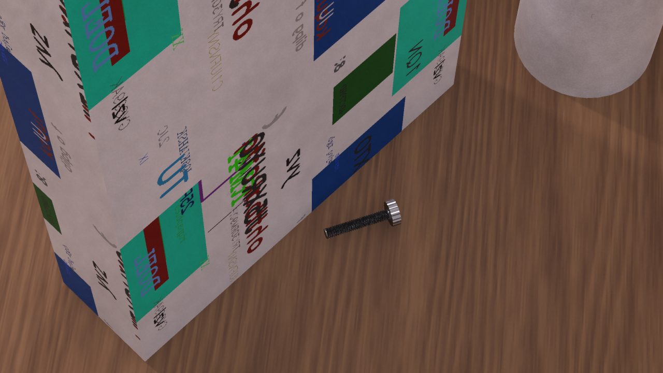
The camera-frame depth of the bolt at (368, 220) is 74.1 cm.
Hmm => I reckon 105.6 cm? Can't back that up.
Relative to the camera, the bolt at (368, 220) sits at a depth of 74.1 cm.
